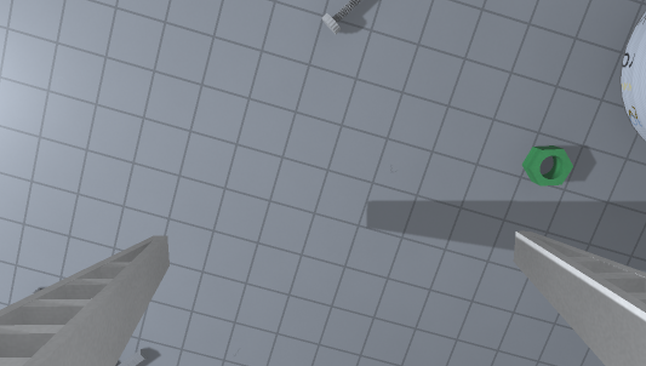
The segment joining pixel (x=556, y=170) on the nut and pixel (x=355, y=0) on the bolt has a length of 93 mm.
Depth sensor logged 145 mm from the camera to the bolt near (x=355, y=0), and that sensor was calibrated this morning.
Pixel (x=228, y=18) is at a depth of 149 mm.
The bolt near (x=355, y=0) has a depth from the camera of 145 mm.
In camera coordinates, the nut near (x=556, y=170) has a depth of 165 mm.
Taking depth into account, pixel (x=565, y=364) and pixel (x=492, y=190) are 79 mm apart.
